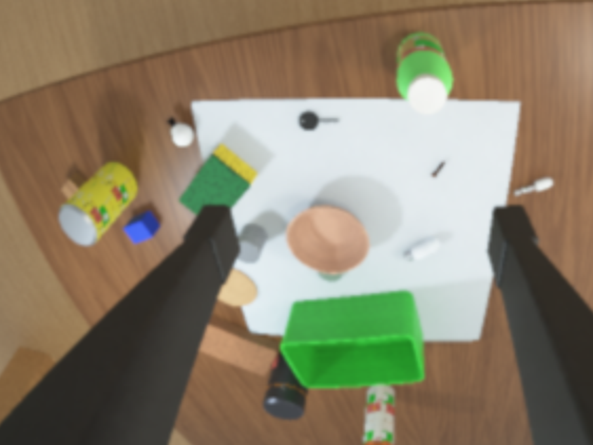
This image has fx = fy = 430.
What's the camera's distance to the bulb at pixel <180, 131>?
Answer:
Estimated at 523mm.
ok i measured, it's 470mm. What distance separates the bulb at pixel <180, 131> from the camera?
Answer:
It's 470mm.
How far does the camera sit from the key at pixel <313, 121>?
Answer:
The camera is 445mm from the key at pixel <313, 121>.
